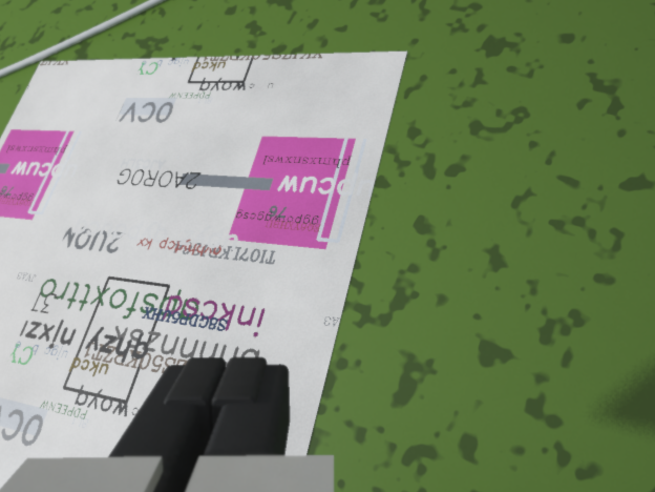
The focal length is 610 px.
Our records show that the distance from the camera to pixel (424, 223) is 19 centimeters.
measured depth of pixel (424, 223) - 19 centimeters
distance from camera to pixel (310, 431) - 17.2 centimeters
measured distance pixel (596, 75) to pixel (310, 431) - 14.2 centimeters
